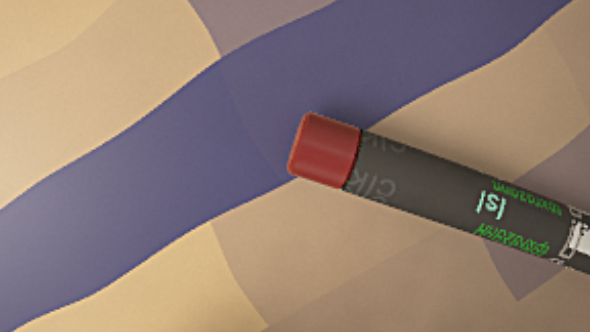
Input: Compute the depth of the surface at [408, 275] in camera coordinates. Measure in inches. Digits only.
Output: 6
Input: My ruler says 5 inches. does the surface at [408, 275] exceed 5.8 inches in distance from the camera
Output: No
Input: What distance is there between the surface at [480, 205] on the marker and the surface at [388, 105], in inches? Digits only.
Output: 1.2
